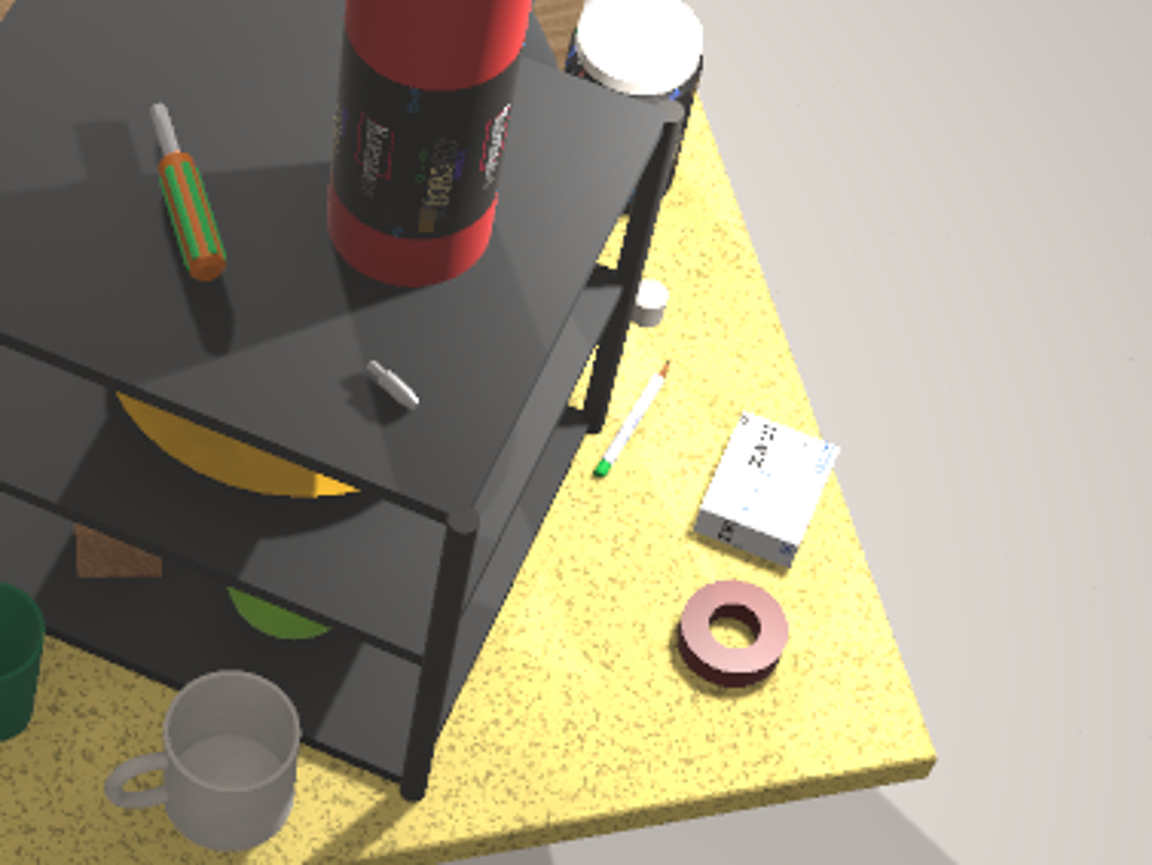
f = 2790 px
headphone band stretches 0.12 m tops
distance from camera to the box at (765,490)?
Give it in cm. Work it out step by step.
Real size ~ 6.4 cm
Endpoints: (718, 470), (815, 508)
Apparent size = sqrt((815 - 718)**2 + (508 - 470)**2) = 104 px
Distance = focal length * real size / apparent size = 2790 * 6.4 / 104 = 171.7 cm
